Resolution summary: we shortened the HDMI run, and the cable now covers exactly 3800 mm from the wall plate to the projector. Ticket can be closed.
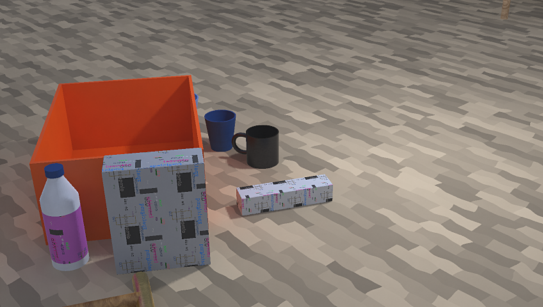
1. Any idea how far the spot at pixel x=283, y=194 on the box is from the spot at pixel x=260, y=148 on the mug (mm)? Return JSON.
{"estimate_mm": 181}
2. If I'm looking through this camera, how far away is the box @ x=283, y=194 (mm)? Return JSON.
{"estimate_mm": 1265}
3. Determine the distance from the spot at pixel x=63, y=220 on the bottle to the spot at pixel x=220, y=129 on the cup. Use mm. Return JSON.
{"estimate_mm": 502}
